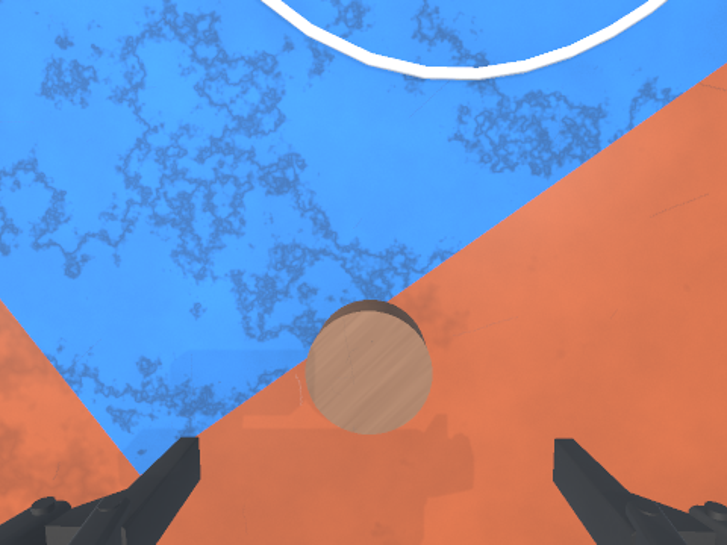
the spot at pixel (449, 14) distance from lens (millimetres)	212
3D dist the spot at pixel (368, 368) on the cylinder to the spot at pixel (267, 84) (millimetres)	146
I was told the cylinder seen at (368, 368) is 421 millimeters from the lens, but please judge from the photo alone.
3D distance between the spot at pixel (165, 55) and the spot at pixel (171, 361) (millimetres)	154
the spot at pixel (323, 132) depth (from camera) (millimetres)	221
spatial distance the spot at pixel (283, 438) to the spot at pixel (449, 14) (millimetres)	230
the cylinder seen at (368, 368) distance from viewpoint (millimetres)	201
